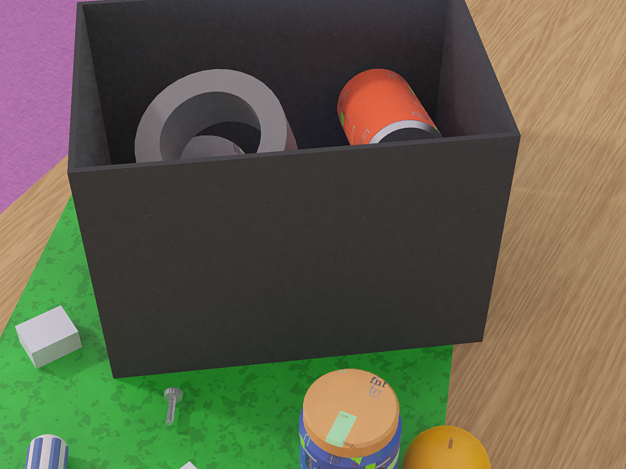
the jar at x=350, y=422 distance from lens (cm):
67
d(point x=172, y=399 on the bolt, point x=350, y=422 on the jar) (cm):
18
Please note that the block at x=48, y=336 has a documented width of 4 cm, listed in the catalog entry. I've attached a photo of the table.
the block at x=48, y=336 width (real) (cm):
4
